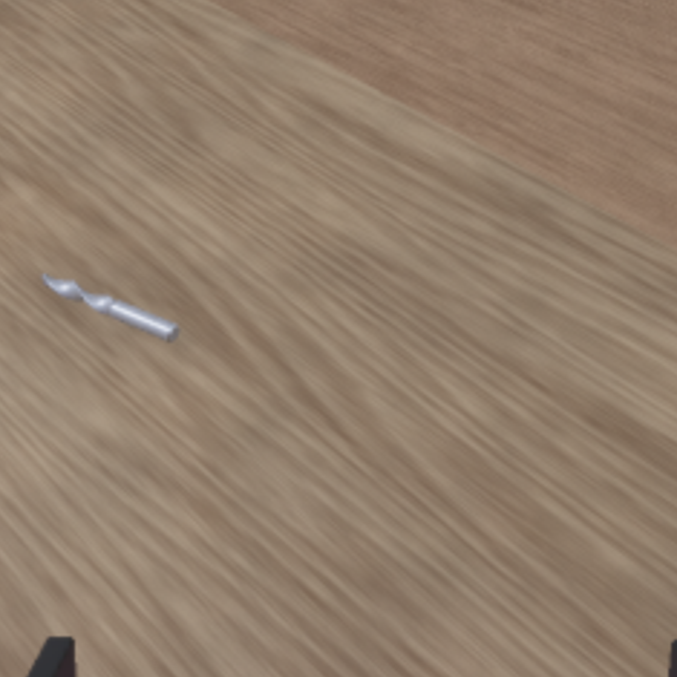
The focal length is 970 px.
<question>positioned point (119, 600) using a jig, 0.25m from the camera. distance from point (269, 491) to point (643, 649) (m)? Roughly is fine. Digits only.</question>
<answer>0.1</answer>
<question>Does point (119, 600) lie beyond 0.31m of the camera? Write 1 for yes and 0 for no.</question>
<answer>0</answer>
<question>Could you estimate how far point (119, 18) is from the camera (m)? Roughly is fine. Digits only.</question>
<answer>0.44</answer>
